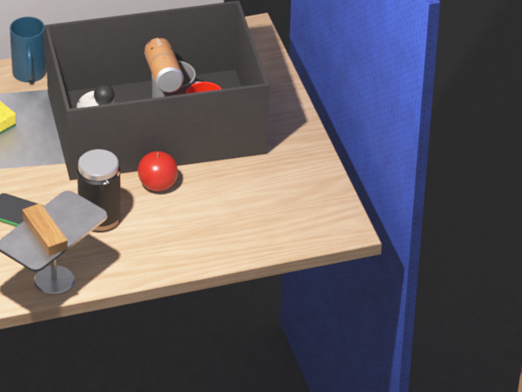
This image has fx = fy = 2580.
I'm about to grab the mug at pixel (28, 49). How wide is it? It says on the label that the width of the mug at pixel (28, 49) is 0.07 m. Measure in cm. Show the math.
True span = 7.0 cm (as stated)
There's nothing to calculate: the width is 7.0 cm.
